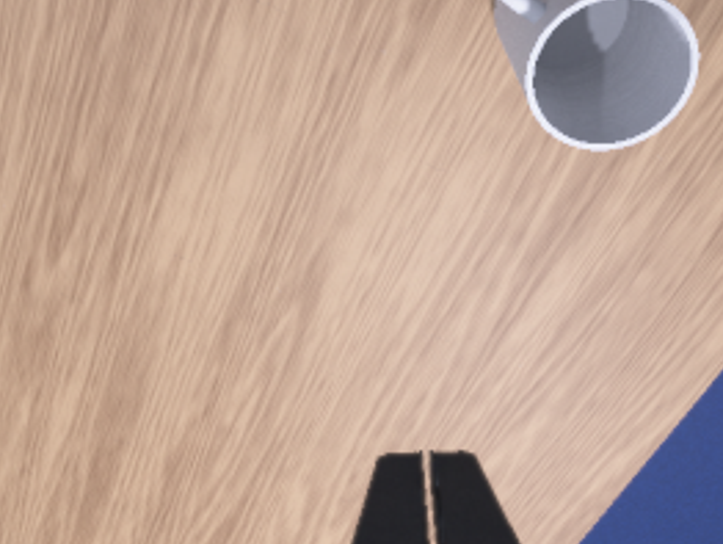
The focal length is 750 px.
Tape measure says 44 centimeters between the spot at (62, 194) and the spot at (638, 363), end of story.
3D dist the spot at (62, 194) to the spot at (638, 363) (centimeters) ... 44
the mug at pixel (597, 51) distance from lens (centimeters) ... 43
